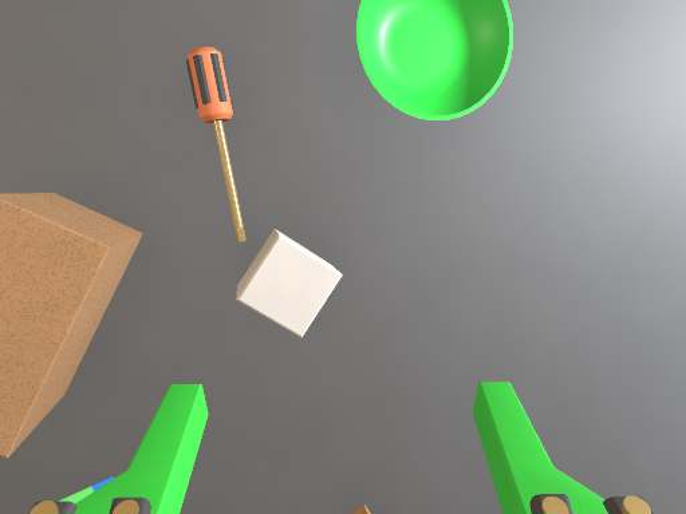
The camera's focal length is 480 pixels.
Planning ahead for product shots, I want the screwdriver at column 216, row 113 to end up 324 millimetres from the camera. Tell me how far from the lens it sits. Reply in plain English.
Roughly 310 millimetres from the viewpoint.

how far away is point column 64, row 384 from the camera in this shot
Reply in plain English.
About 318 millimetres from the camera.

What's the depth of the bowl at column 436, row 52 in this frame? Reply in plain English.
Maybe 351 millimetres.

